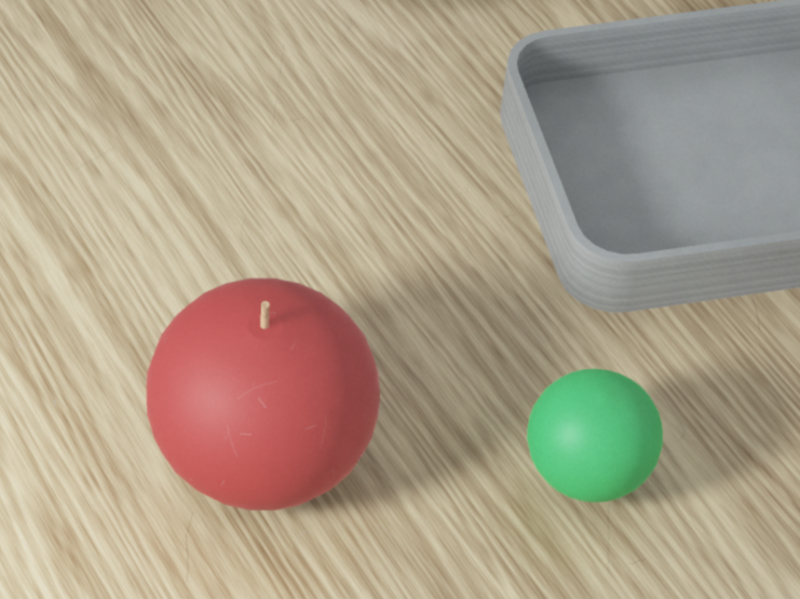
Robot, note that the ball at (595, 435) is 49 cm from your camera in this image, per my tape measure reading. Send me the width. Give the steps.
Depth ≈ 49.0 cm (given)
Opposite edges: (534, 465), (654, 405)
Apparent size = √((654 - 534)² + (465 - 405)²) = 134 px
Focal length ≈ 2170 px
Real size = depth · apparent size / focal length = 49.0 · 134 / 2170 = 3.0 cm
